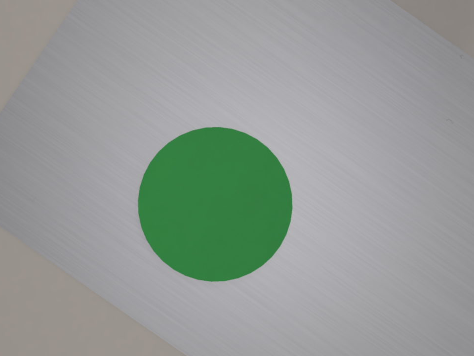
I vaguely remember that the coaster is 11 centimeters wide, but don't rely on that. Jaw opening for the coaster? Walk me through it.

Distance from the camera ≈ 65.5 cm
Edge pixels: (154, 156), (275, 251)
Size in the image = √((275 − 154)² + (251 − 156)²) = 154 px
Focal length ≈ 1120 px
Actual size = distance from the camera × size in the image / focal length = 65.5 × 154 / 1120 = 9.0 cm
